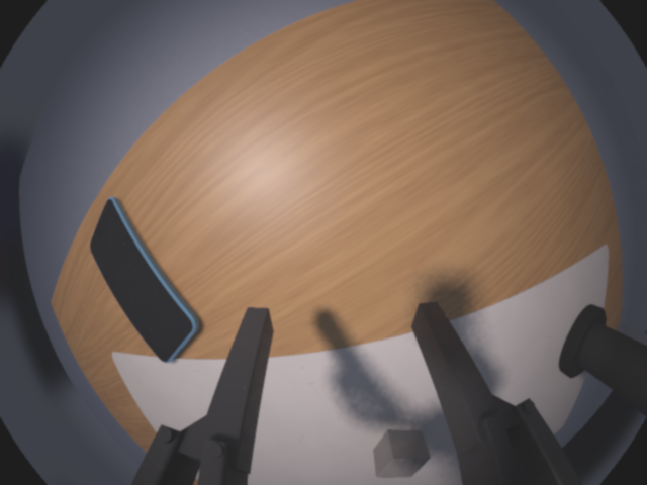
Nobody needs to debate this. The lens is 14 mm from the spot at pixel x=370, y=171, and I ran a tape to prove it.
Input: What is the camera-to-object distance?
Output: About 14 cm, going by the photo. Is 14 mm a typo?
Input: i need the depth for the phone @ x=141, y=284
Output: About 15 cm
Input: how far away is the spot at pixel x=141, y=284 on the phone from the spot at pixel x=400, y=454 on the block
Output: About 26 cm
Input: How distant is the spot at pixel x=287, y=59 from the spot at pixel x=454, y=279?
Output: About 20 cm
